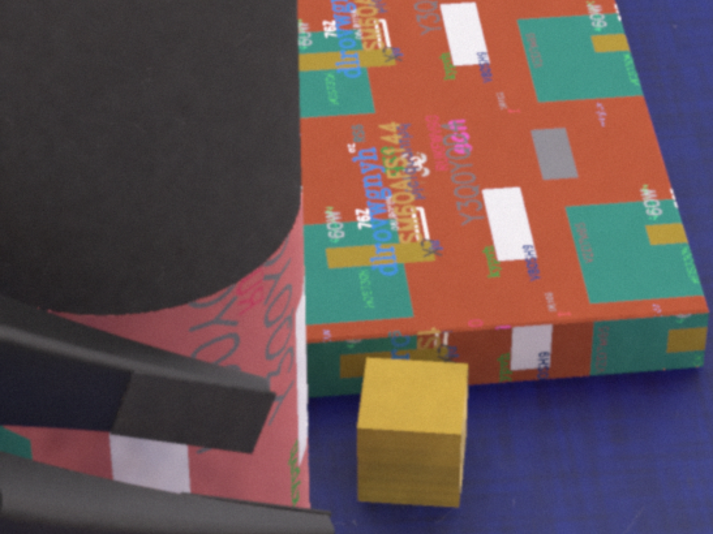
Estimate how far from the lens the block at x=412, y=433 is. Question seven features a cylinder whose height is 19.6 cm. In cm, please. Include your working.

Actual span: about 3.0 cm
Edges: (357, 428), (464, 435)
Span in pixels = sqrt((464 - 357)^2 + (435 - 428)^2) = 107 px
Focal length: about 2810 px
Distance from the camera = focal length * actual span / span in pixels = 2810 * 3.0 / 107 = 78.8 cm
